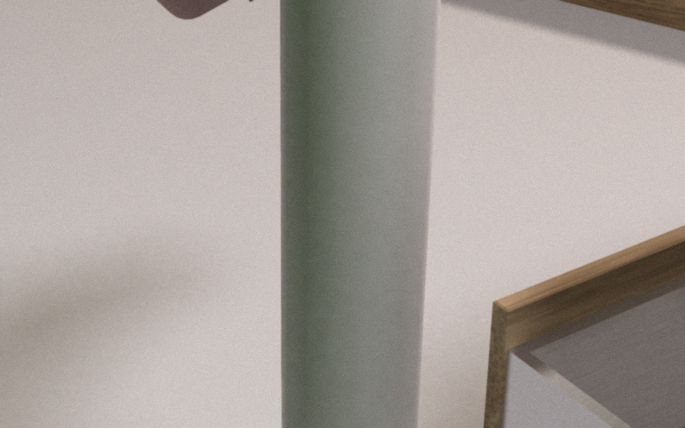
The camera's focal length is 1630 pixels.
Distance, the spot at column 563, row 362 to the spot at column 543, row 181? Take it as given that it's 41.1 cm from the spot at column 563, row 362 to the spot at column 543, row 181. Using the given value, 41.1 cm.
